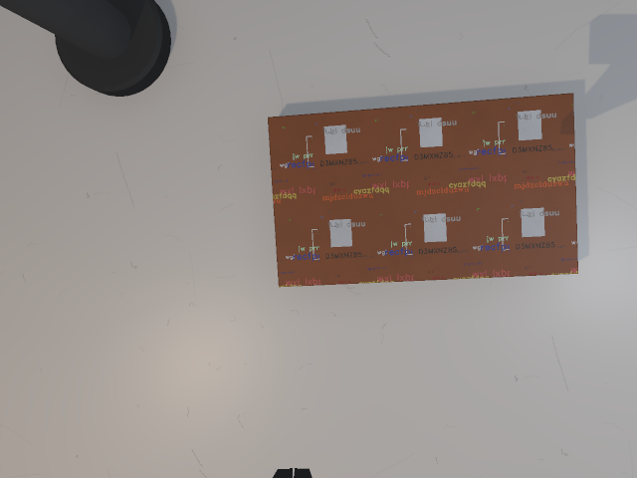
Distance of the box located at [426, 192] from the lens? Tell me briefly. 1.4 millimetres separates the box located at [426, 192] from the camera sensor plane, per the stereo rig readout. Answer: I think there's been a mix-up: it looks like 352 millimetres, not 1.4 millimetres.
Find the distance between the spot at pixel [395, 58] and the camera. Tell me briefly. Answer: Close to 373 millimetres.
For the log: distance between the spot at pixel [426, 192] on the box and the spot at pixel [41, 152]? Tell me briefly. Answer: The distance is about 326 millimetres.
